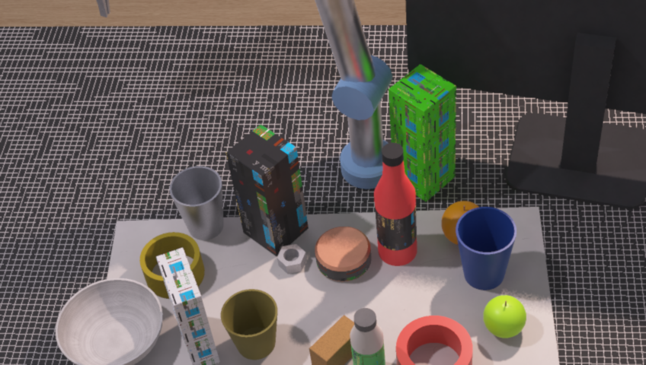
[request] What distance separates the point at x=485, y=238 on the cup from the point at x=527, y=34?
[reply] 0.31 metres.
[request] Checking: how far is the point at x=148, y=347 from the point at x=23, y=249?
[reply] 0.33 metres.
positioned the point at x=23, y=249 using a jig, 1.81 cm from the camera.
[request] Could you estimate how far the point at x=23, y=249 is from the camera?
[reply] About 1.81 metres, going by the photo. Is 1.81 cm a typo?
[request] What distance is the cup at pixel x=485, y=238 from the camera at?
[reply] 1.69 metres.
